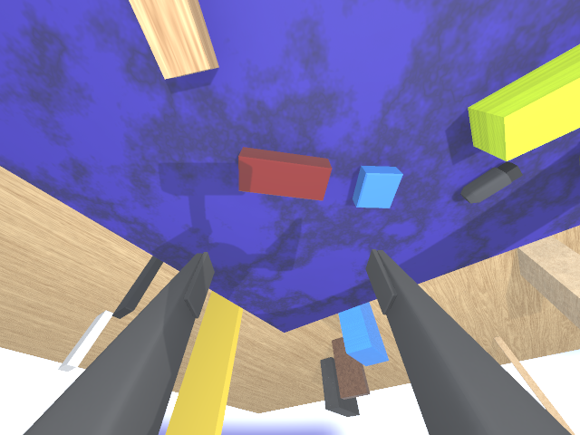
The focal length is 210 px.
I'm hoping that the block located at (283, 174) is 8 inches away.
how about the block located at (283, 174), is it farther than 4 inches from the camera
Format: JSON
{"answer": true}
